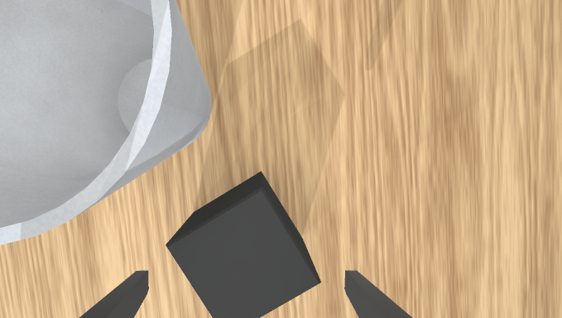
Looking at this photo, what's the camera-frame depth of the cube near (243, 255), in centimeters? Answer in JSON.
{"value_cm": 9.6}
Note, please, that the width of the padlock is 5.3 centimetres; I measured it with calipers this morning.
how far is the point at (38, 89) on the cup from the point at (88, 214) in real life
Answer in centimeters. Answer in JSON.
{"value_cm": 7.8}
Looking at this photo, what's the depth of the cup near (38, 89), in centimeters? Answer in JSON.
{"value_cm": 8.1}
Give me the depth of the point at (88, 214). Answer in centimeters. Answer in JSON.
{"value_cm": 13.1}
